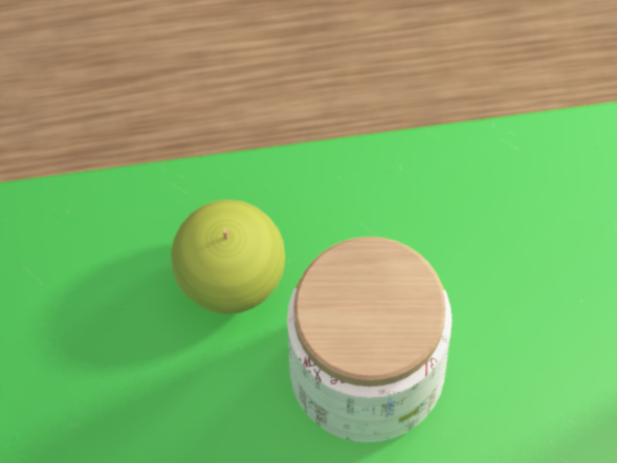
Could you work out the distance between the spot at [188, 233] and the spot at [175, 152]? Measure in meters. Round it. approx. 1.1 m
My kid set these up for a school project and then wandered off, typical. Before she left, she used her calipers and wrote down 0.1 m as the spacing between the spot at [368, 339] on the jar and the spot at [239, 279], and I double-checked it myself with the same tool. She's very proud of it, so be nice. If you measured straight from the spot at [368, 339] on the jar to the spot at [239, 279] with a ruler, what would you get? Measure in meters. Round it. 0.1 m
